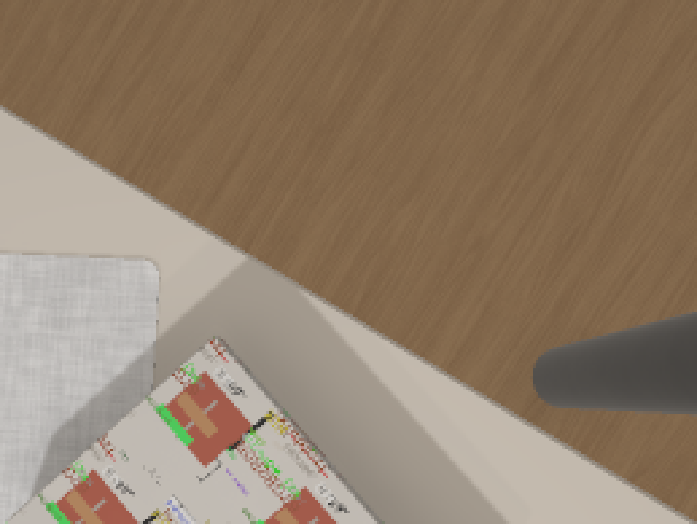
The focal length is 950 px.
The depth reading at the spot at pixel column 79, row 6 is 1.5 metres.
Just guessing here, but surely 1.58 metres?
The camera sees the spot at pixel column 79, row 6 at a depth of 1.5 metres.
